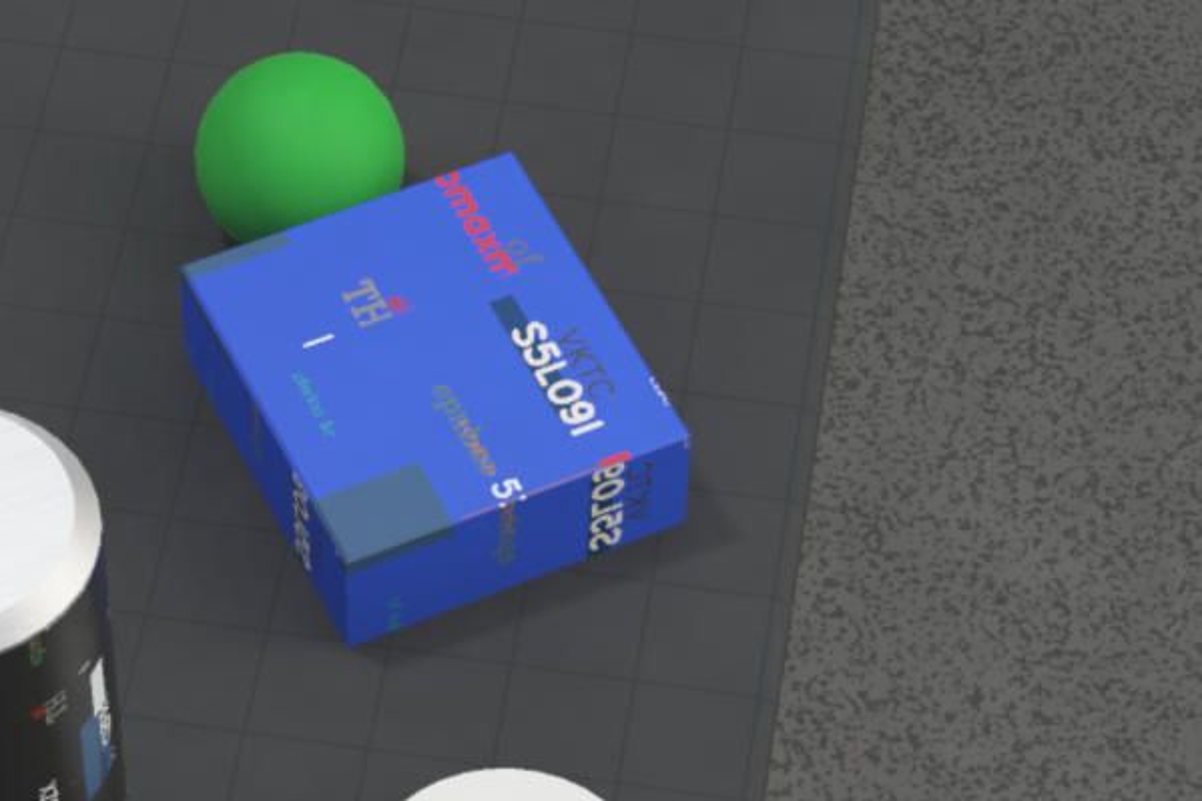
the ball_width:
41 millimetres
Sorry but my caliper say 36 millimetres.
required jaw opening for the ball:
36 millimetres
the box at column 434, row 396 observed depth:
780 millimetres
